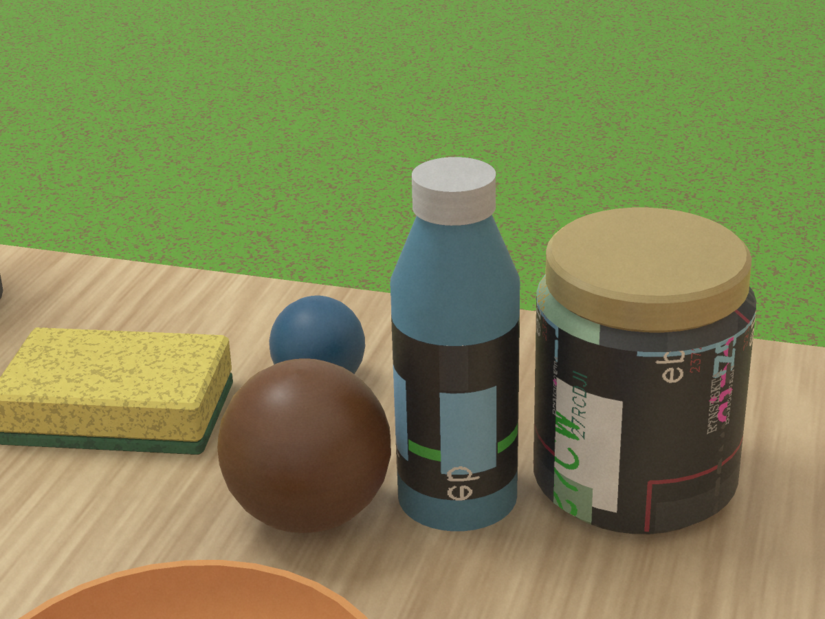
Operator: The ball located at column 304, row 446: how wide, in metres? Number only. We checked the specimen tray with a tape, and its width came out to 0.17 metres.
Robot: 0.065
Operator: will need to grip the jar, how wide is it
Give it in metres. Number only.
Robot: 0.08
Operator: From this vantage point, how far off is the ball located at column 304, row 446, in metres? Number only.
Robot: 0.539
